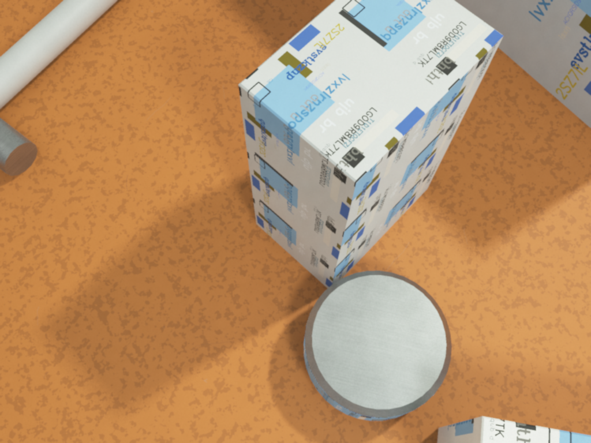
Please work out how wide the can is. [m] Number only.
0.086

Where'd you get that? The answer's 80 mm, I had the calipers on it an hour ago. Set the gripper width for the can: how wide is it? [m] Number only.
0.08

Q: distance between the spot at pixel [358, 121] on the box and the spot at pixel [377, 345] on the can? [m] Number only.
0.142

